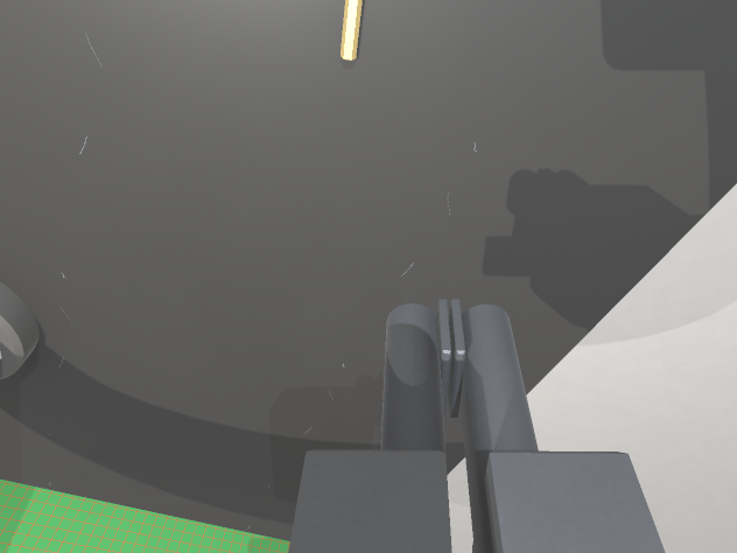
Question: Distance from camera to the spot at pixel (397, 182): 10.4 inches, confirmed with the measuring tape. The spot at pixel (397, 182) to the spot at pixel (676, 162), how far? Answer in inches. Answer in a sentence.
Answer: I get 5.4 inches.

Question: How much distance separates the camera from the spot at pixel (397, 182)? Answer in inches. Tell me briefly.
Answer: 10.4 inches, as you mentioned.

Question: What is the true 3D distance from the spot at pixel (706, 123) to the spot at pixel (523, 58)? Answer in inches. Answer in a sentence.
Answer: It comes to 3.7 inches.

